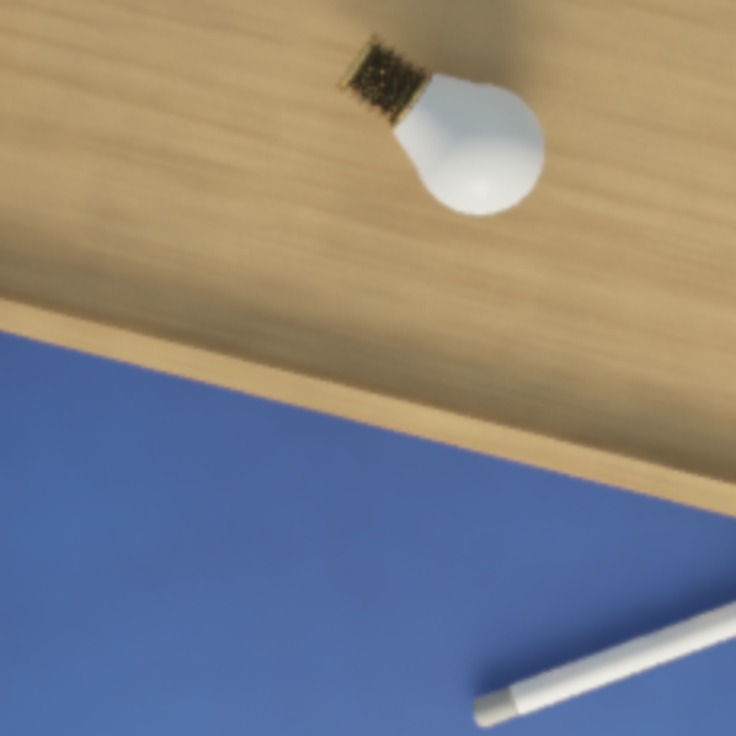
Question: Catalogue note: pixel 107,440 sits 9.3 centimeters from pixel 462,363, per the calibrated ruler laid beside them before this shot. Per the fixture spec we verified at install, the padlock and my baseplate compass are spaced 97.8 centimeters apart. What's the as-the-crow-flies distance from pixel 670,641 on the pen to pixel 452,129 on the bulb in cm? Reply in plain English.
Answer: A string stretched from pixel 670,641 on the pen to pixel 452,129 on the bulb would measure 14.7 cm.

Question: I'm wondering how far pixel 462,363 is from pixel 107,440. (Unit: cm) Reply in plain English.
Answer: In the real scene, pixel 107,440 and pixel 462,363 are separated by 9.3 cm, point to point.

